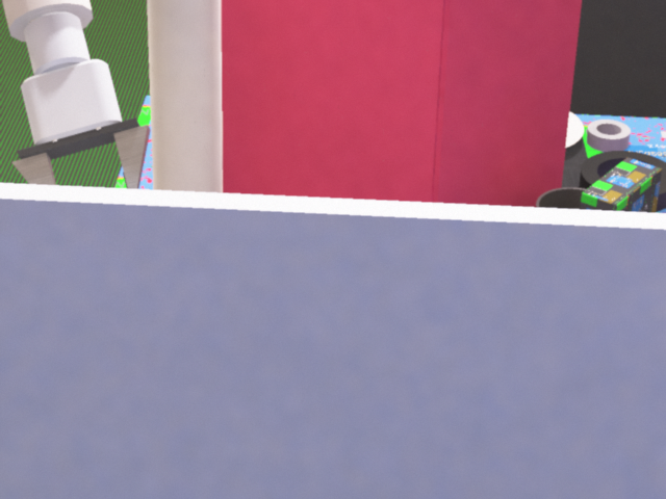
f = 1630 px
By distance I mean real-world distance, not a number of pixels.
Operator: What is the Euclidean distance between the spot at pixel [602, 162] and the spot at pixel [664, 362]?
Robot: 88.2 cm
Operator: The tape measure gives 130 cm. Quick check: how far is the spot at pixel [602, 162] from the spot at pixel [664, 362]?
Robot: 130 cm
